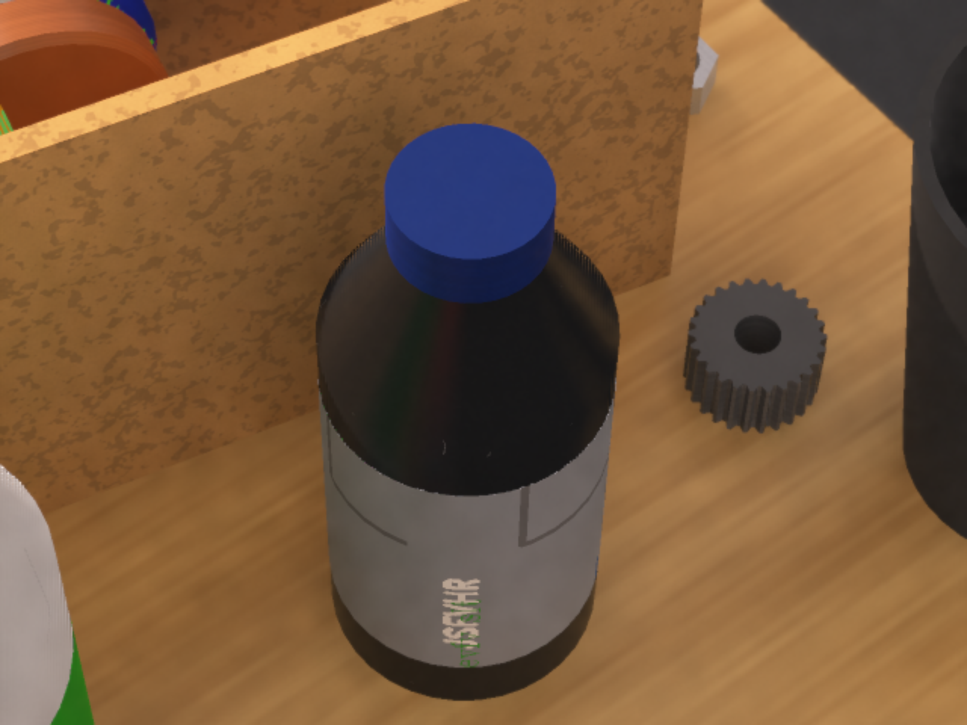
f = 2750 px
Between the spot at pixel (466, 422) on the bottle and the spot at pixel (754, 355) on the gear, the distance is 5.1 inches.
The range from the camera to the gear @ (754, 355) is 24 inches.
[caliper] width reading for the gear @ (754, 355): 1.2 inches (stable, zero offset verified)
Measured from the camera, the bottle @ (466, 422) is 19.7 inches away.
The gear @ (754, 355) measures 1.2 inches across.
